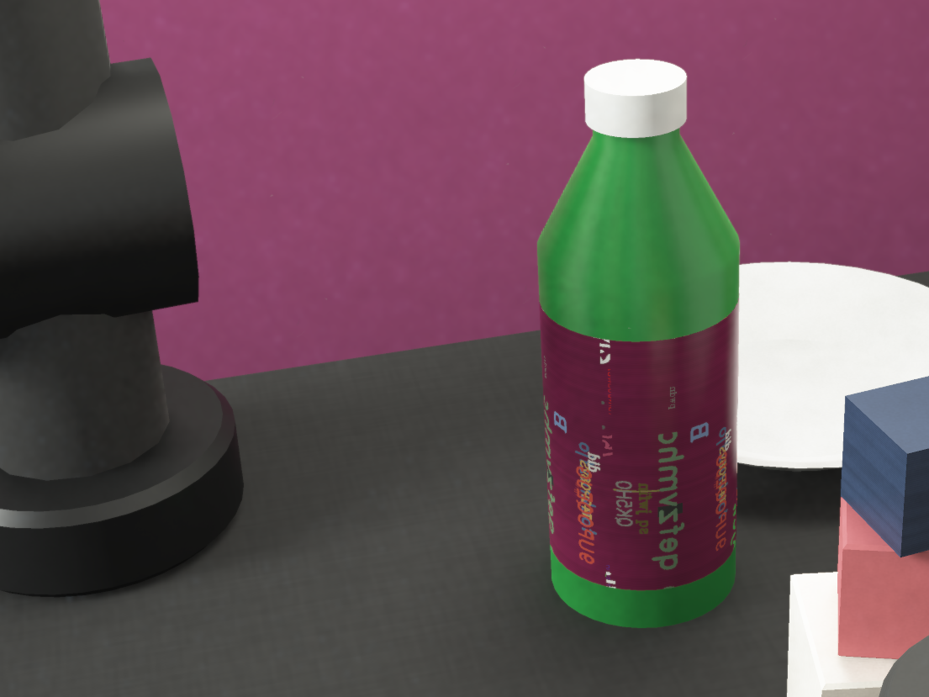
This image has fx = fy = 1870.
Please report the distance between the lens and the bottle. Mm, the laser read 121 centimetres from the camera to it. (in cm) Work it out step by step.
Distance from the camera ~ 121.0 cm, as given
Answer: 121.0 cm
